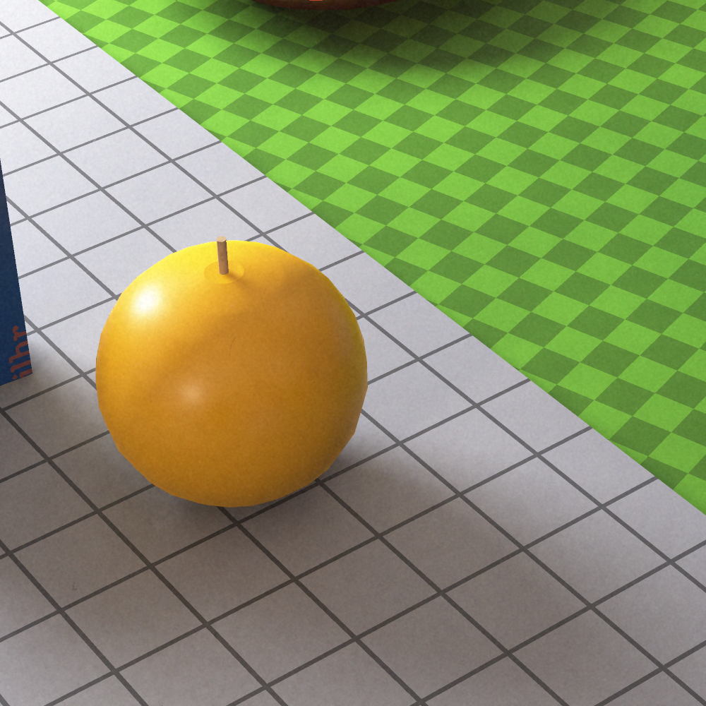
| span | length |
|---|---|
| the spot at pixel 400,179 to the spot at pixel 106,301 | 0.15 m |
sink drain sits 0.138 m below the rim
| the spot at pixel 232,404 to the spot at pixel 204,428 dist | 0.013 m |
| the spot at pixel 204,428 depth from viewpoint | 0.74 m |
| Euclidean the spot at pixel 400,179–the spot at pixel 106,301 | 0.15 m |
